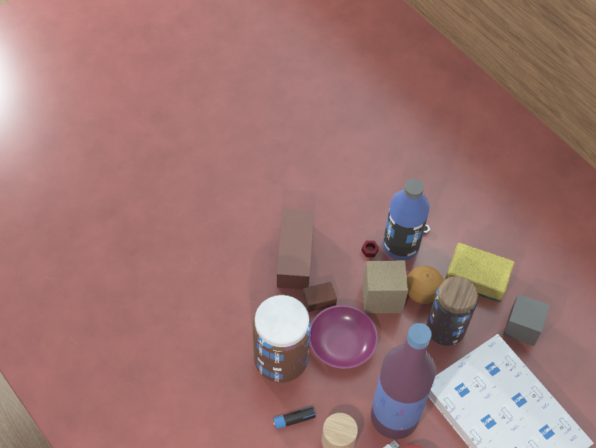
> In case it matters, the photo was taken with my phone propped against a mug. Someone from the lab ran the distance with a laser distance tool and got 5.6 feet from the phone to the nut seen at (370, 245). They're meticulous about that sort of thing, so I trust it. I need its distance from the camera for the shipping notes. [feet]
5.6 feet
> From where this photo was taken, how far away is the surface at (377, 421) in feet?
About 5 feet
